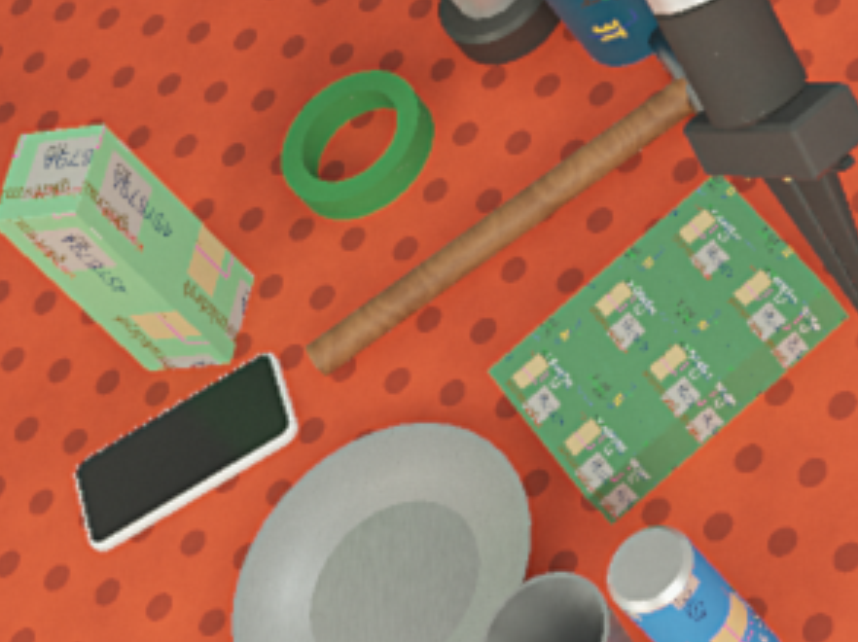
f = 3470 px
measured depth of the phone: 2.3 m.
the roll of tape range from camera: 2.4 m.
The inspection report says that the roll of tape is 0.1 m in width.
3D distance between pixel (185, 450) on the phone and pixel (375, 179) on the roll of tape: 0.2 m.
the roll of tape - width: 0.1 m.
